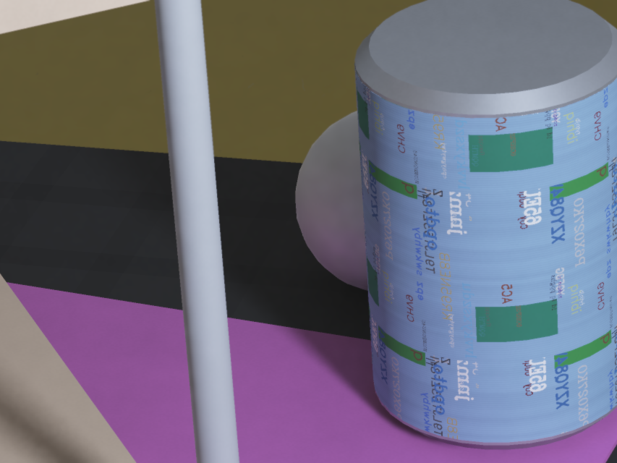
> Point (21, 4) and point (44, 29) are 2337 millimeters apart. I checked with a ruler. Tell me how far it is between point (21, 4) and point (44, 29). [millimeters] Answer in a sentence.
Going straight from point (21, 4) to point (44, 29) covers 2337 millimeters.
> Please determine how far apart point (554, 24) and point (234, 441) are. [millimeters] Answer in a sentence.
Measured point to point, point (554, 24) and point (234, 441) are 185 millimeters apart.
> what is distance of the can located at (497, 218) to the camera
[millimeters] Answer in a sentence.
Relative to the camera, the can located at (497, 218) sits at a depth of 987 millimeters.
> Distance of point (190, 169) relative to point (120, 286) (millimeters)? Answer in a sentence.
The distance from point (120, 286) to point (190, 169) is 275 millimeters.
